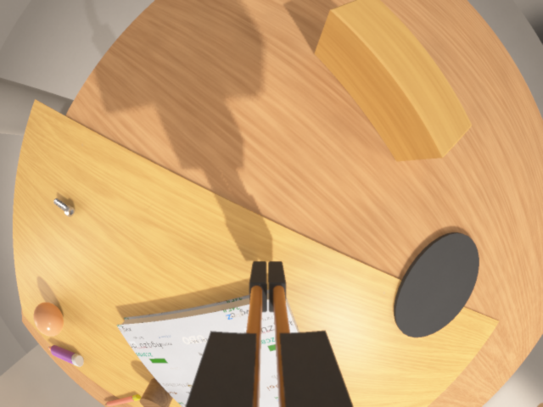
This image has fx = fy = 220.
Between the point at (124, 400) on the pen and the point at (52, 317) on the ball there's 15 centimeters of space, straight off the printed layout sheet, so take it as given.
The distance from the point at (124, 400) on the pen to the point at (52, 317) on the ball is 15 centimeters.
